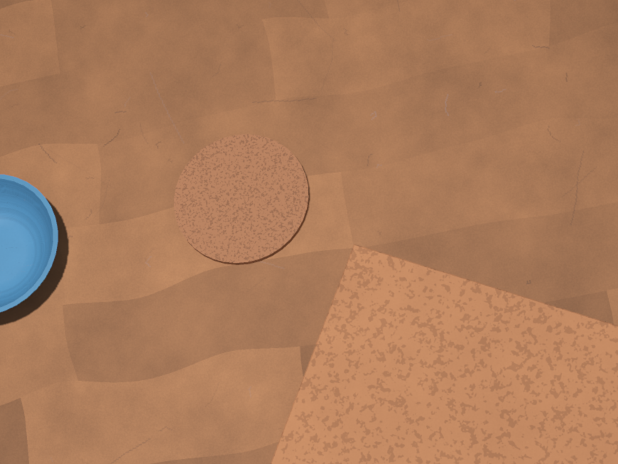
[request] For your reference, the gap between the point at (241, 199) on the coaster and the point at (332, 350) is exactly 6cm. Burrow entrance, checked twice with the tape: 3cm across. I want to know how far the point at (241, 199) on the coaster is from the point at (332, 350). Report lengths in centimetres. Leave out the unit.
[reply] 6
